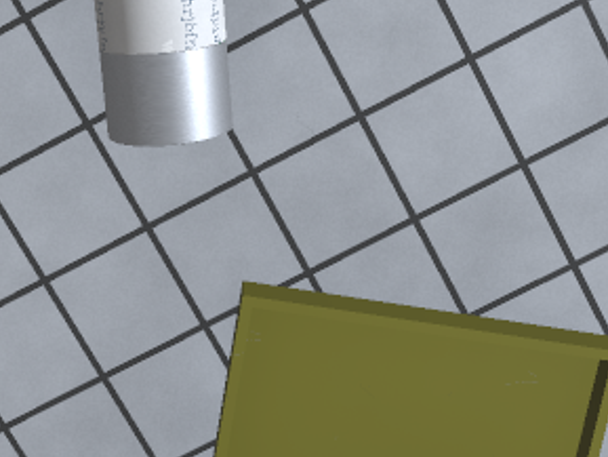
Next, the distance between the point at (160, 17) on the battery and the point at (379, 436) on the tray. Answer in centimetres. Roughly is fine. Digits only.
14

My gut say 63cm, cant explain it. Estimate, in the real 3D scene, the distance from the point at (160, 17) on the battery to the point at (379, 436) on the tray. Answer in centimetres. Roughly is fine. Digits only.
14

